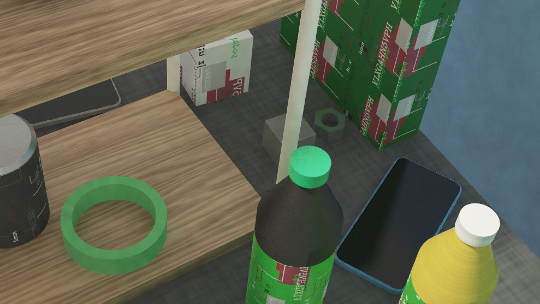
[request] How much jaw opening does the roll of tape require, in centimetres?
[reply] About 9.5 centimeters
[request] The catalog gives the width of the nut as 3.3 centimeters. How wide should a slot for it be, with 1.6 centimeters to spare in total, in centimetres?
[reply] 4.9 centimeters
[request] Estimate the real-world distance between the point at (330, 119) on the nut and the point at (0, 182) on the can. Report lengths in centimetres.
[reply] About 38 centimeters
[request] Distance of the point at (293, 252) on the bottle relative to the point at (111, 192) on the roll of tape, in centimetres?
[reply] About 24.9 centimeters
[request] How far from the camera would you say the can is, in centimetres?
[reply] About 71.1 centimeters
